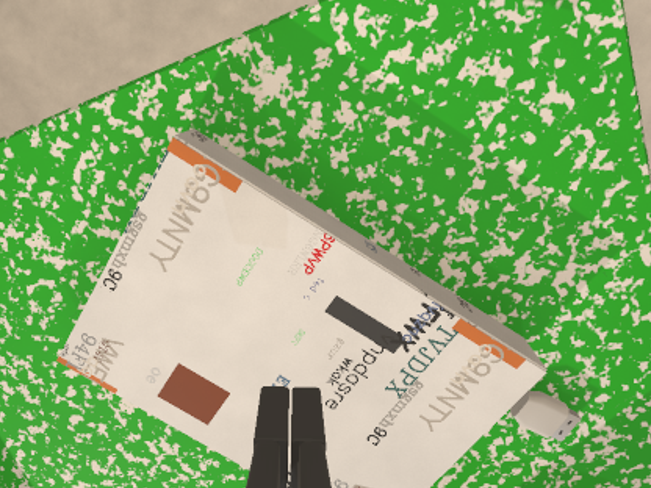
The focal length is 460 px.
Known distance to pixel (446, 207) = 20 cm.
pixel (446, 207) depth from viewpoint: 20 cm
